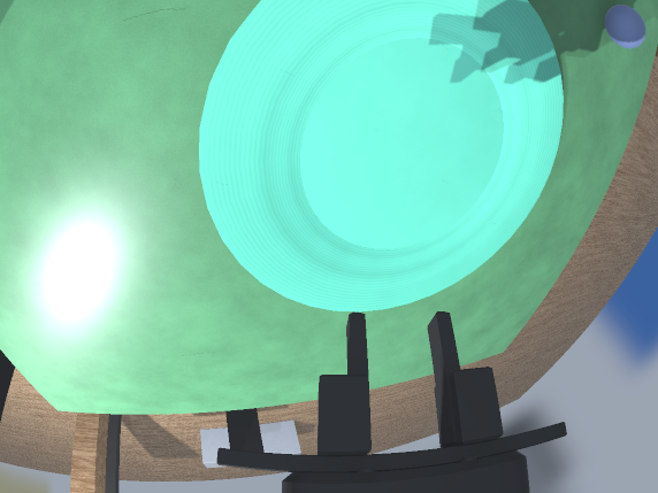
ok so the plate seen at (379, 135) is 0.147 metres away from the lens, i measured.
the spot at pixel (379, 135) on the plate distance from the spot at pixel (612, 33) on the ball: 0.188 metres
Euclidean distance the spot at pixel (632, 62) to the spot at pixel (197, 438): 2.441 metres
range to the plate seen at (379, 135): 0.147 metres
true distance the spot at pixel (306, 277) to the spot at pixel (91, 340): 0.164 metres
